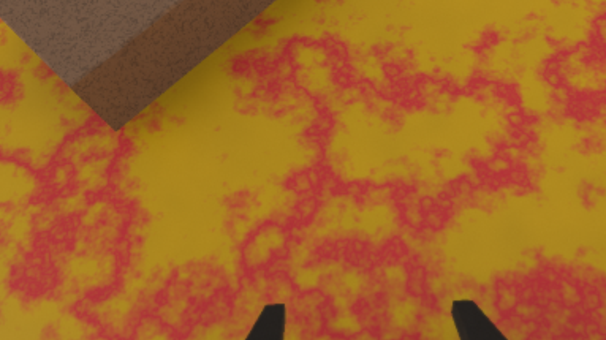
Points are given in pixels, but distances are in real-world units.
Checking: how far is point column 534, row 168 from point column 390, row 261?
about 0.064 metres
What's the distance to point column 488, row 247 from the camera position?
about 0.141 metres
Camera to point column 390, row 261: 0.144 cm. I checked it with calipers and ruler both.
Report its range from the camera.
0.144 cm can't be right. It looks like about 0.144 metres.
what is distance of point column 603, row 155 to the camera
about 0.15 metres
